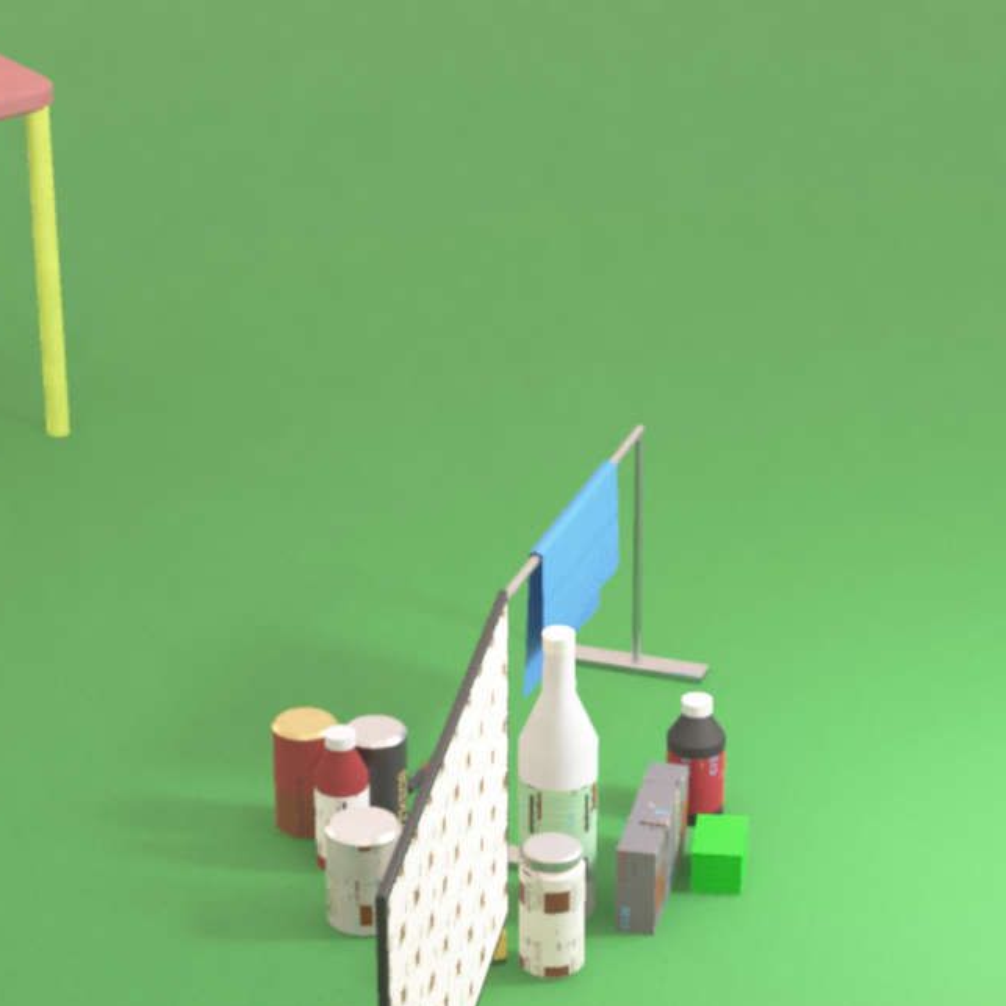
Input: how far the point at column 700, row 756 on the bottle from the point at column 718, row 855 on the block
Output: about 0.14 m
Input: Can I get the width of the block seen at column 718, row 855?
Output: about 0.05 m
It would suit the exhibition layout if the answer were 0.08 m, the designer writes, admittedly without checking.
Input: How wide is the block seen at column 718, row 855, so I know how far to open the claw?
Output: about 0.05 m
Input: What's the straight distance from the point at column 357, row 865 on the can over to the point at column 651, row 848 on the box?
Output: about 0.29 m
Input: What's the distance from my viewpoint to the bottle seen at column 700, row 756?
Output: about 3.66 m
